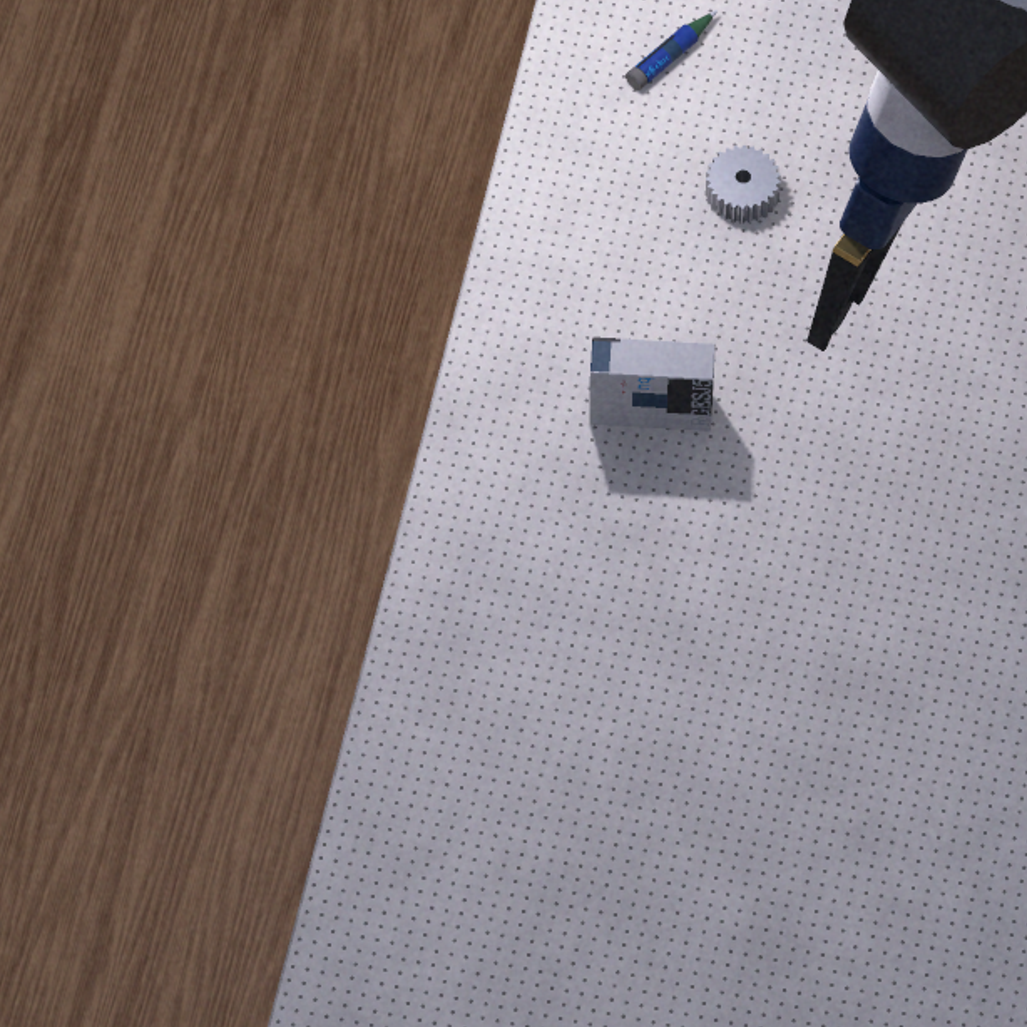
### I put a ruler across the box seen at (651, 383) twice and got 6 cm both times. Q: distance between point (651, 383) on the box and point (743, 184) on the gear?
Approximately 15 cm.

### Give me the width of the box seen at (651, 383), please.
6 cm.

